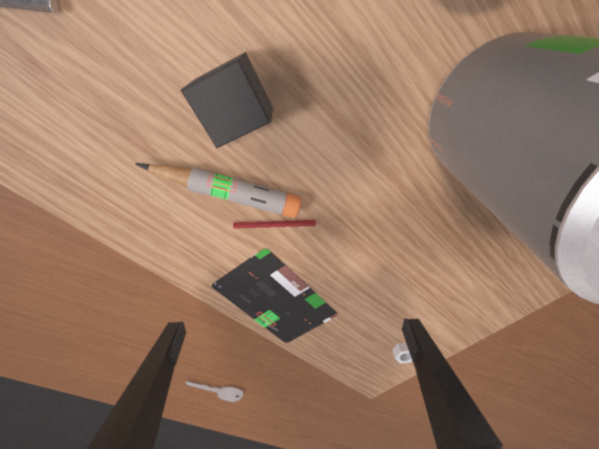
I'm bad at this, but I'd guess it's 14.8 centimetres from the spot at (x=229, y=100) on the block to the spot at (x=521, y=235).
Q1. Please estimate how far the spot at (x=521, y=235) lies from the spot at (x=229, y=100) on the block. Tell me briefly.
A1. Estimated: 12.5 centimetres.

